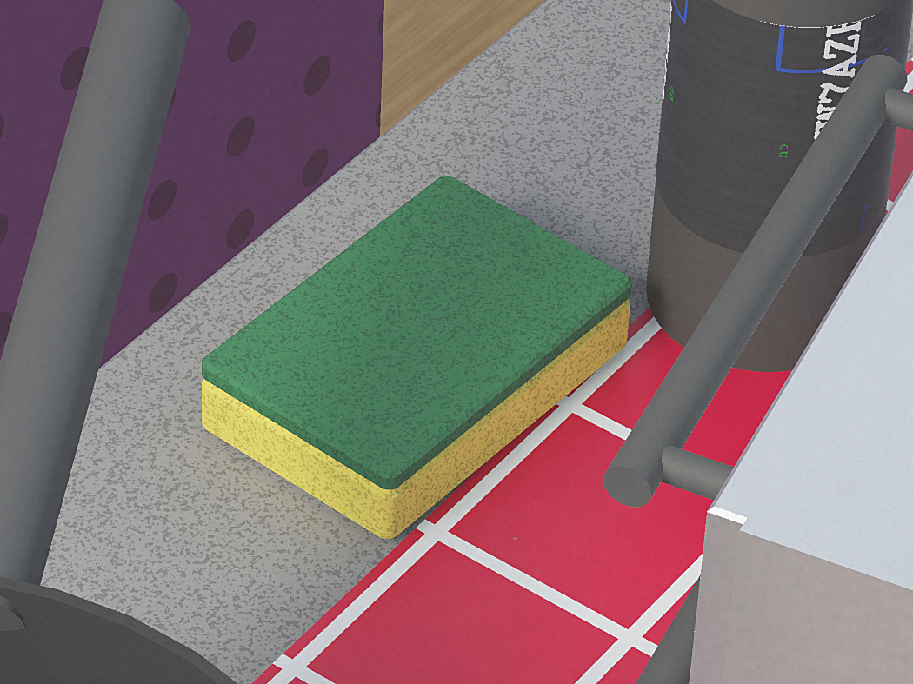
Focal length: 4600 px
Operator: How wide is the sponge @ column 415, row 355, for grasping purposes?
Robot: approximately 6.8cm
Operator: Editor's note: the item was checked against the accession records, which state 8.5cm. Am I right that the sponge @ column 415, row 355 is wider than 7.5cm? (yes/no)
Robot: yes
